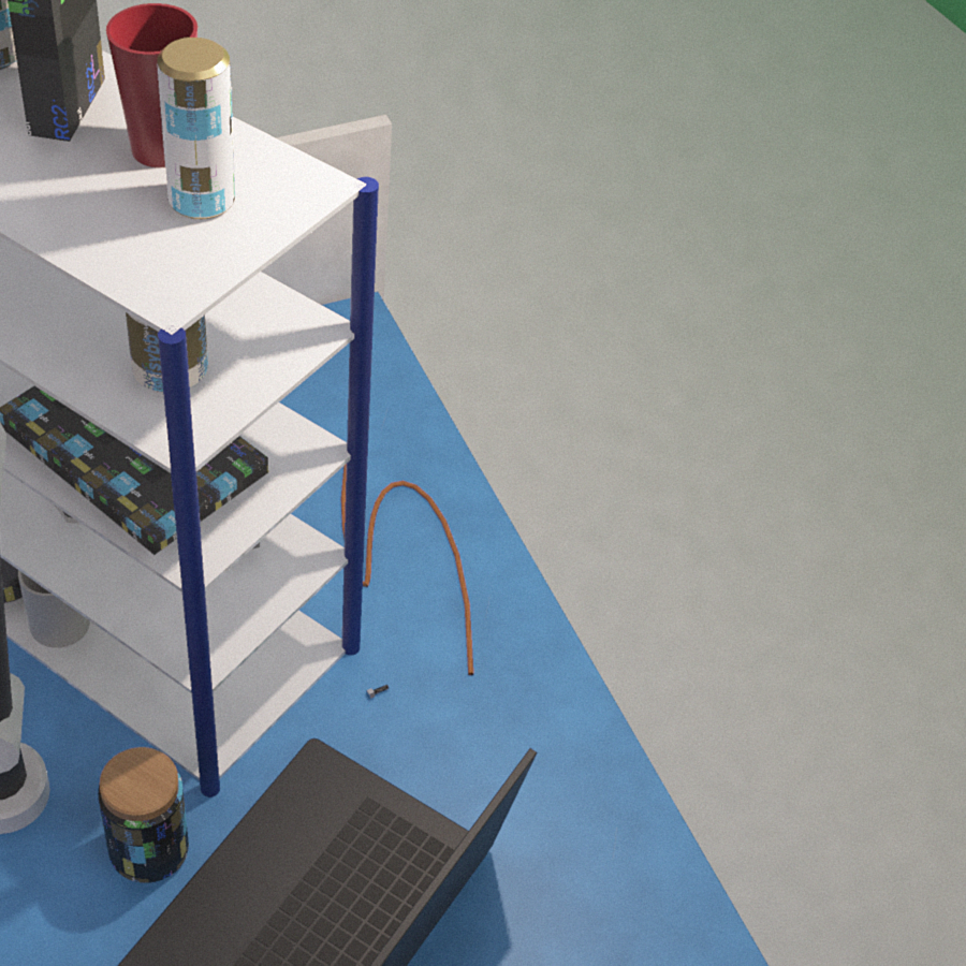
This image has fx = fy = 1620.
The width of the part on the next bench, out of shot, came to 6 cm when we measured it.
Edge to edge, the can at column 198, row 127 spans 5 cm.
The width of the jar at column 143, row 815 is 8 cm.
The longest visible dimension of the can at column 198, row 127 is 14 cm.
